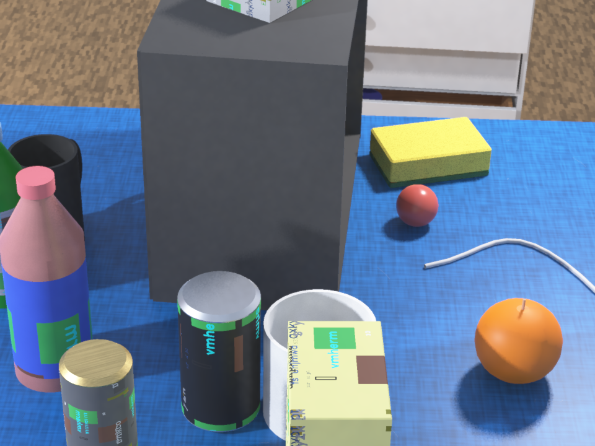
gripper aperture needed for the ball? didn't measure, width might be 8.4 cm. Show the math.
Distance ≈ 134.4 cm
Opposite edges: (396, 205), (437, 205)
Apparent size = 437 − 396 = 41 px
Focal length ≈ 1340 px
Actual size = distance × apparent size ÷ focal length = 134.4 × 41 ÷ 1340 = 4.1 cm
